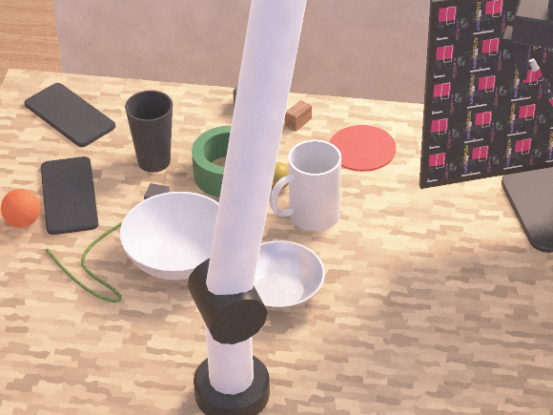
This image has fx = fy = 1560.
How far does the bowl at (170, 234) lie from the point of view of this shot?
2.22 m
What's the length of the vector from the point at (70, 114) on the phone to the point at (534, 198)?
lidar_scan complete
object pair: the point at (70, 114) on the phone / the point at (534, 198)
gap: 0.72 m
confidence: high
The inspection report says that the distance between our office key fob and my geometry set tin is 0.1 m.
0.72 m
